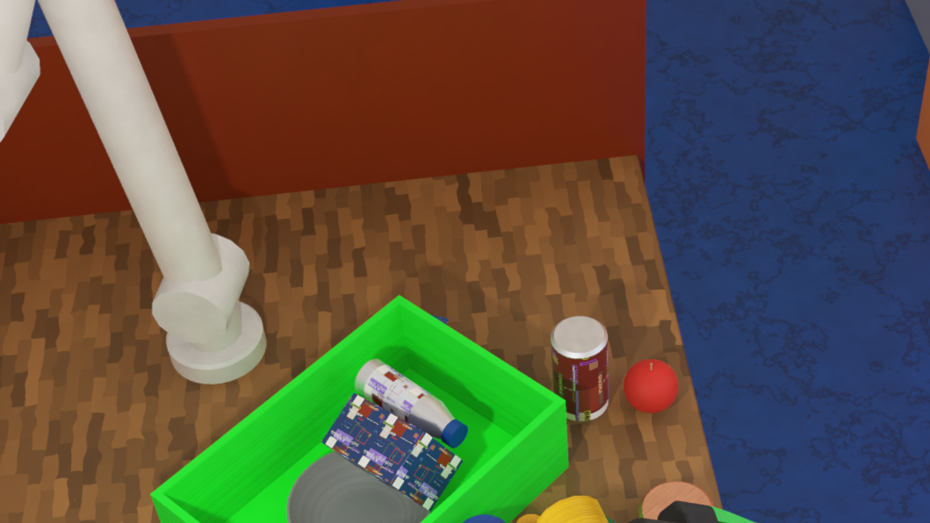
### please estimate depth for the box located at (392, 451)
1.74 metres.

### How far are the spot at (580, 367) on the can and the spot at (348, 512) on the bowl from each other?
0.31 metres.

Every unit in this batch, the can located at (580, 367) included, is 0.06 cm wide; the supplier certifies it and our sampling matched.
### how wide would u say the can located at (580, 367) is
Roughly 0.06 metres. The 0.06 cm figure must have the wrong number or unit.

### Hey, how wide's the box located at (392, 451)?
0.07 metres.

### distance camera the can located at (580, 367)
1.84 metres.

